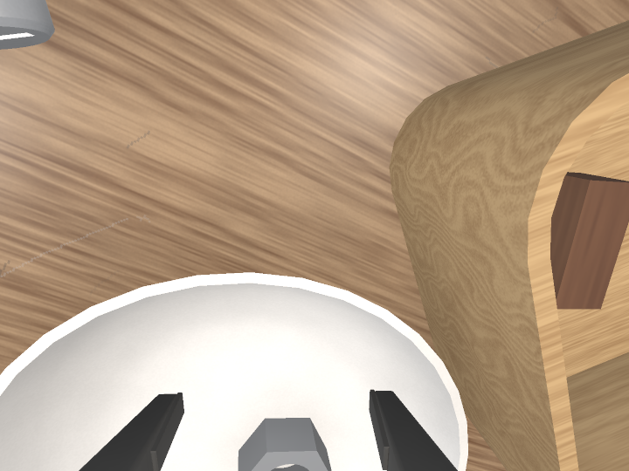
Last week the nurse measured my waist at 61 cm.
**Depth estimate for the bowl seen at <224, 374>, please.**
~14.8 cm.

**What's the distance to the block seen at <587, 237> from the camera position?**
~12.9 cm.

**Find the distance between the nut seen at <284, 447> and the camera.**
~14.4 cm.

